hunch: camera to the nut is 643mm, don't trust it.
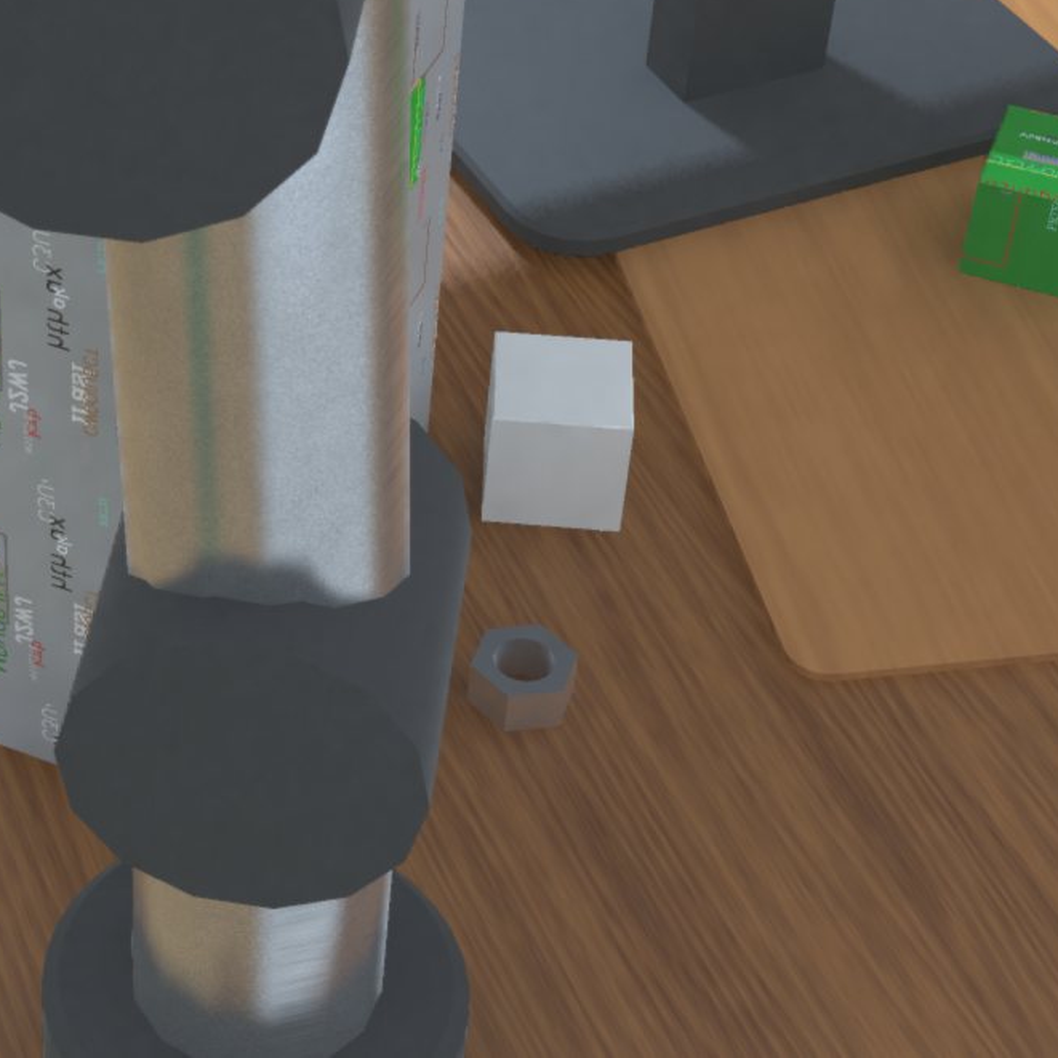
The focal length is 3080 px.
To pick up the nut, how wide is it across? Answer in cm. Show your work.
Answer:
Depth ≈ 82.2 cm
Opposite edges: (469, 677), (573, 677)
Size in pixels = 573 - 469 = 104 px
Physical size = depth · size in pixels / focal length = 82.2 · 104 / 3080 = 2.8 cm
